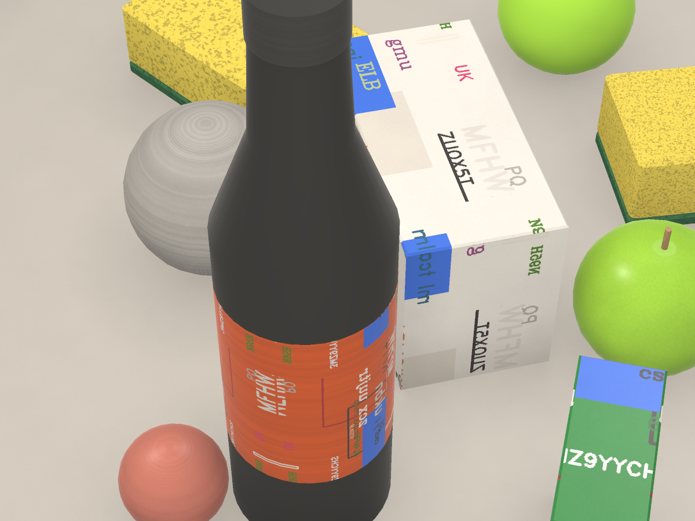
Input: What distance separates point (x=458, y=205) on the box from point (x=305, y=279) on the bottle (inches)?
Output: about 5 inches
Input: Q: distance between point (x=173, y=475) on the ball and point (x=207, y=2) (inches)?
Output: about 10.3 inches
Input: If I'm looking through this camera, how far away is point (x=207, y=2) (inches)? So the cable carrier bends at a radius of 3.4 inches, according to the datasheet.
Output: about 27.9 inches
